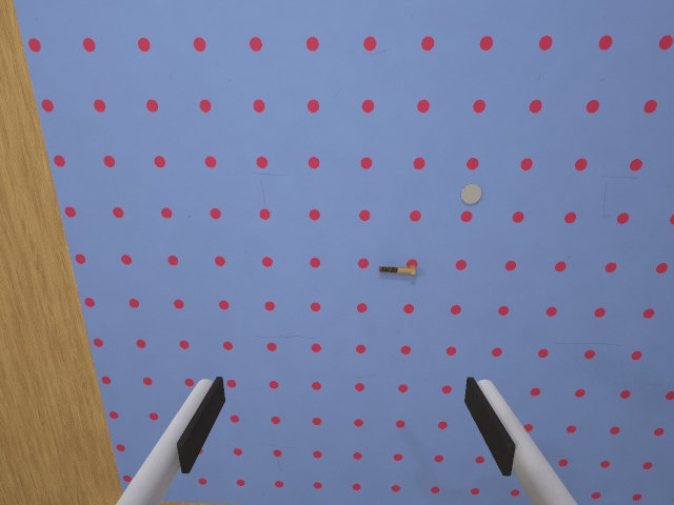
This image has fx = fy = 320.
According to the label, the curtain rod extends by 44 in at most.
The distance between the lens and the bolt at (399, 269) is 12.5 in.
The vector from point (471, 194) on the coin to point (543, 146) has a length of 3 in.
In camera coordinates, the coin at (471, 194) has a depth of 11.8 in.
